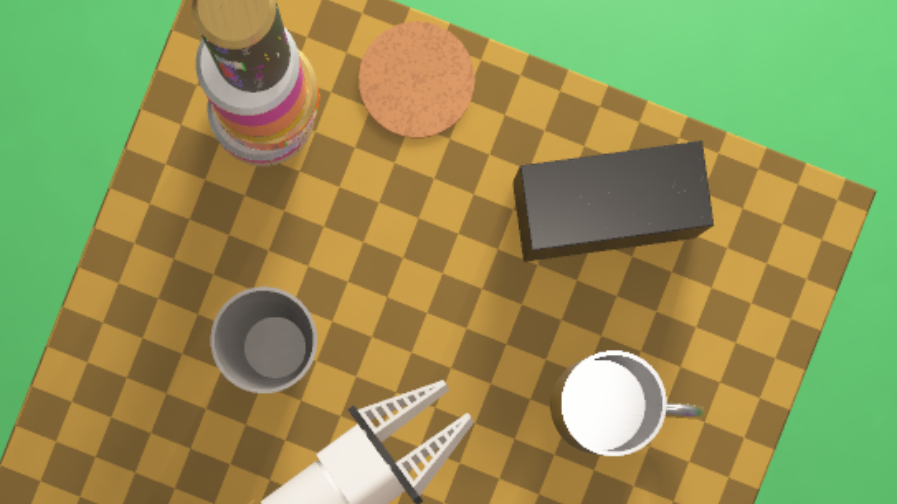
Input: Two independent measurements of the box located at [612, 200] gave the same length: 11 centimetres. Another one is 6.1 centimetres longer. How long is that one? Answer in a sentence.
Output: That would be 17.1 centimetres.
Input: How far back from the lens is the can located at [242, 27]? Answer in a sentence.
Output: It's 73 centimetres away.
